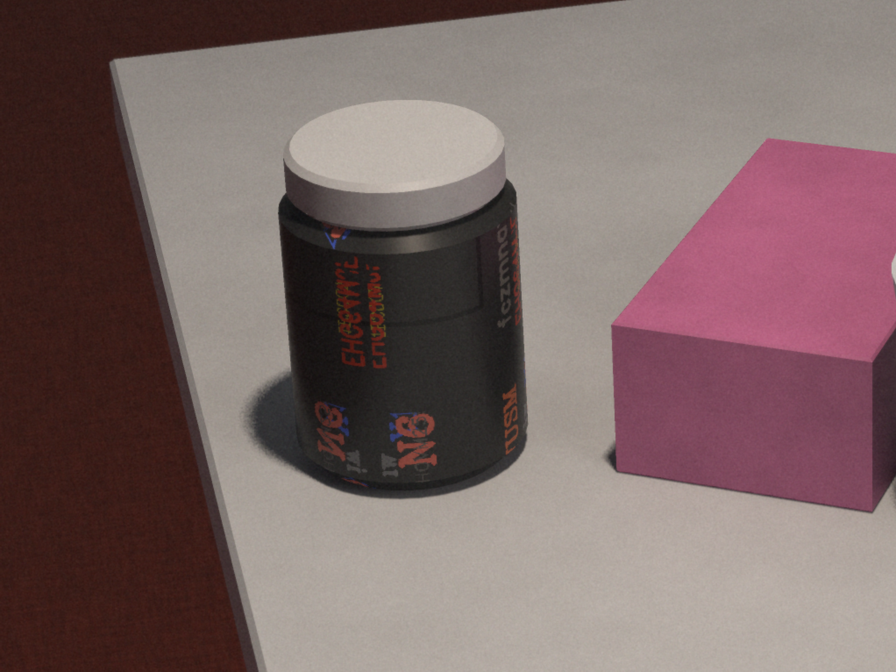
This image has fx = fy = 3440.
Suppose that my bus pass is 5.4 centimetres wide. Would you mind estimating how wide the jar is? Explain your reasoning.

Depth ≈ 101.6 cm
Opposite edges: (286, 301), (520, 289)
Size in pixels = √((520 − 286)² + (301 − 289)²) = 234 px
Actual size = depth × size in pixels ÷ focal length = 101.6 × 234 ÷ 3440 = 6.9 cm
